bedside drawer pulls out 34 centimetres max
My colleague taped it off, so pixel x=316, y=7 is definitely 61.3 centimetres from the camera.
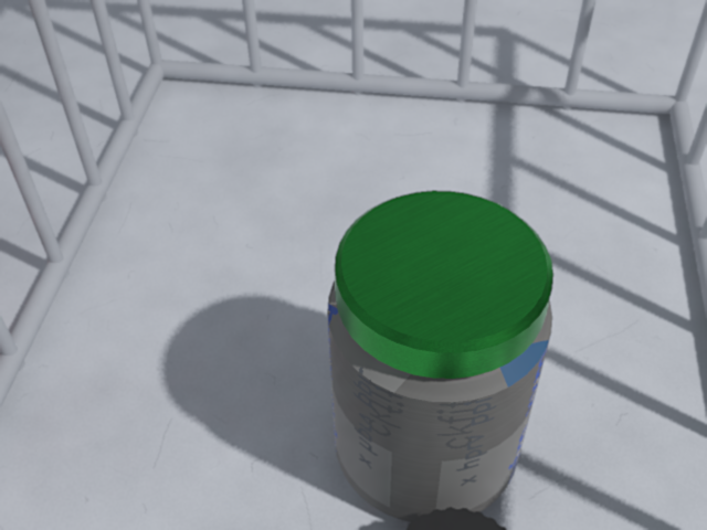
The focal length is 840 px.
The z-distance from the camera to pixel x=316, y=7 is 61.3 centimetres.
